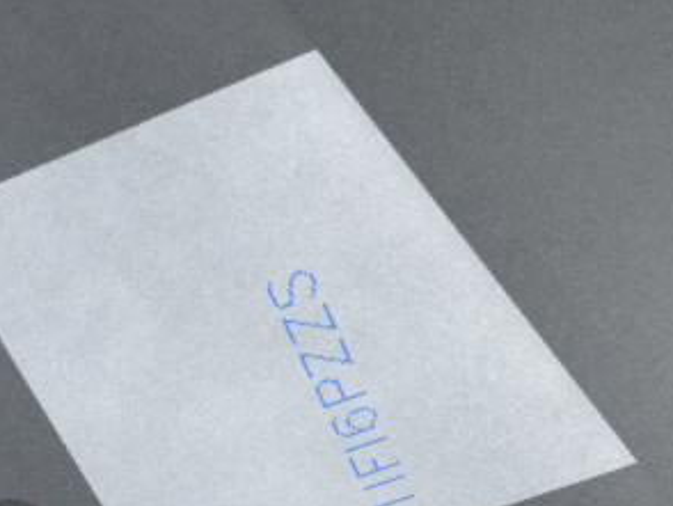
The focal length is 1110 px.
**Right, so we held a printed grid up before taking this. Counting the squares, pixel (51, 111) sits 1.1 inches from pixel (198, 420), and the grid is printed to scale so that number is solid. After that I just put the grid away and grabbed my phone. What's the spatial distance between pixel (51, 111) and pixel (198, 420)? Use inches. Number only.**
1.1

